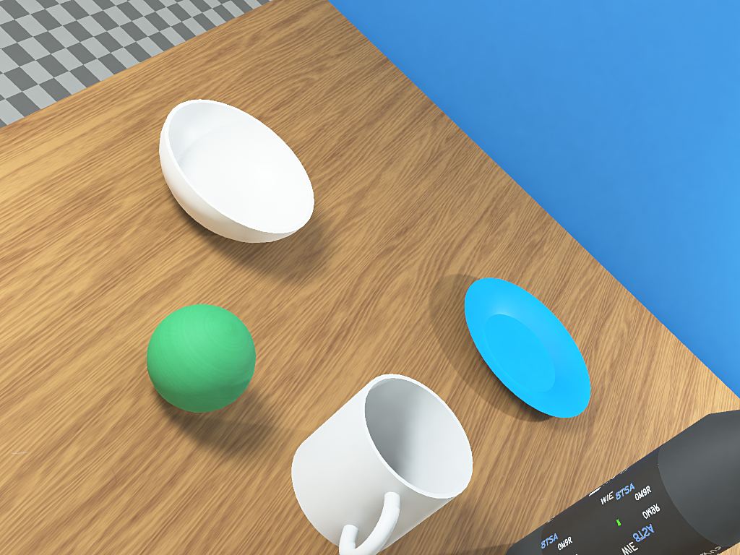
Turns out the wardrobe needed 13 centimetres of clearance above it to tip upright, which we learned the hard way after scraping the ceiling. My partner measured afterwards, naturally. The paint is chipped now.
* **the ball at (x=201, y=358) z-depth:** 62 centimetres
